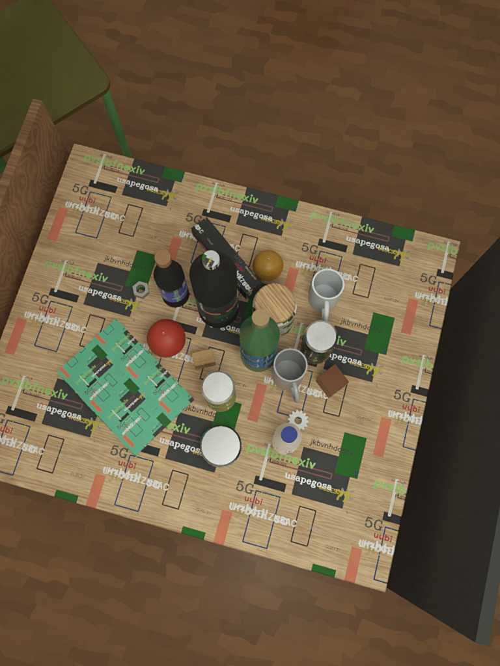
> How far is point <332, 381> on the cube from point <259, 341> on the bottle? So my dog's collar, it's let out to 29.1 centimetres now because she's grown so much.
around 23.4 centimetres
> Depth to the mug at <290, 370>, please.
around 143.6 centimetres
